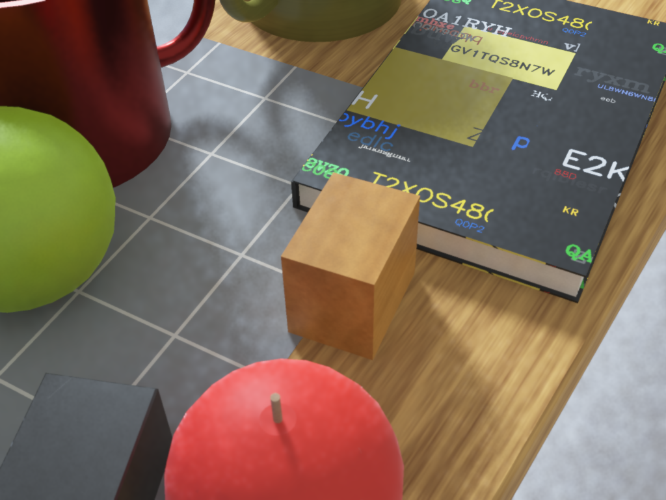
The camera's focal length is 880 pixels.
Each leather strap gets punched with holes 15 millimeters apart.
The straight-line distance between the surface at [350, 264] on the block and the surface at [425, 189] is 75 millimeters.
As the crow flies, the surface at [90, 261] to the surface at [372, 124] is 136 millimeters.
